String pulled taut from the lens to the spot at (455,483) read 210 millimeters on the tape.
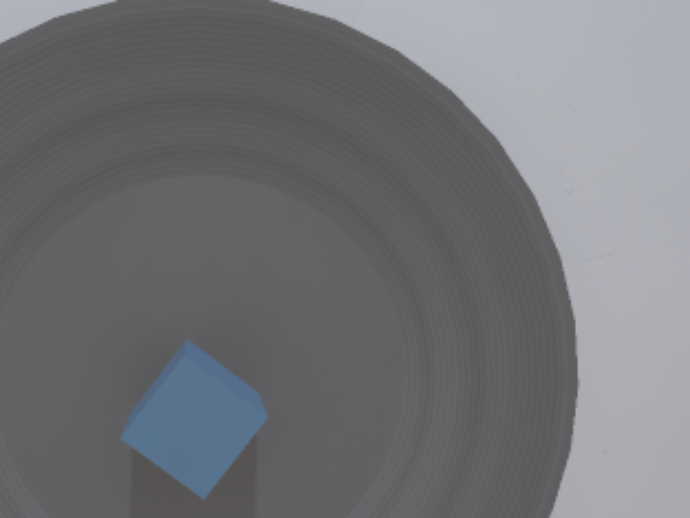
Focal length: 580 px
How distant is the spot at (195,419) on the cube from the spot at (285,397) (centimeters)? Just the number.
4.5

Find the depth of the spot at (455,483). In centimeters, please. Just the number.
21

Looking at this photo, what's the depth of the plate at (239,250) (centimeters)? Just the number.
19.8

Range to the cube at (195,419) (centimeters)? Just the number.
16.4

